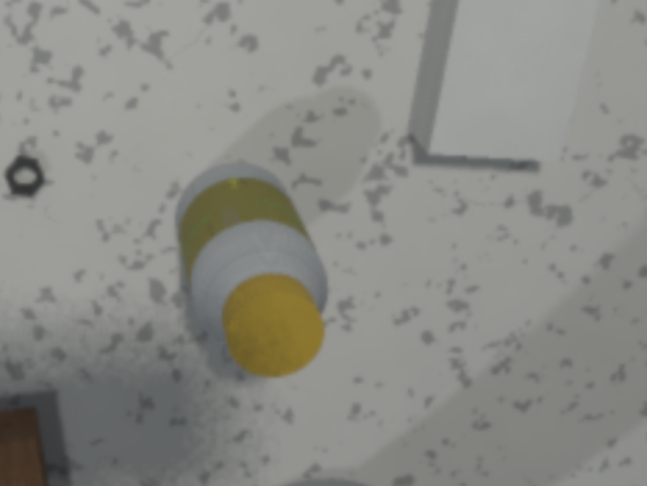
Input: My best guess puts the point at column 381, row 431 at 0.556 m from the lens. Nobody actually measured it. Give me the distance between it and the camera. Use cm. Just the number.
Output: 49.5
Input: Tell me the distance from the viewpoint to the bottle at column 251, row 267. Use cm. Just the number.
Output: 36.7
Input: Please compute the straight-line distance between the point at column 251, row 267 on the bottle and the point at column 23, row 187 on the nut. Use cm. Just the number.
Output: 10.1
